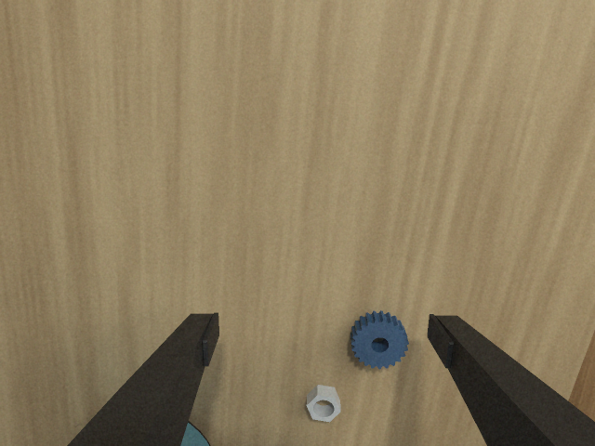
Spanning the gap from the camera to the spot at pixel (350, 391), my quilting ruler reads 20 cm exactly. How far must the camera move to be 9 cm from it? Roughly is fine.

That would be 11 cm.

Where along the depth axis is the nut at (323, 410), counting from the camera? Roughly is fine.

The camera is 20 cm from the nut at (323, 410).

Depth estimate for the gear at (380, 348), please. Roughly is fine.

18 cm from the camera.

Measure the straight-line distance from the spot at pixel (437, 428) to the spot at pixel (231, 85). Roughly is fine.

Straight line: 20 cm.

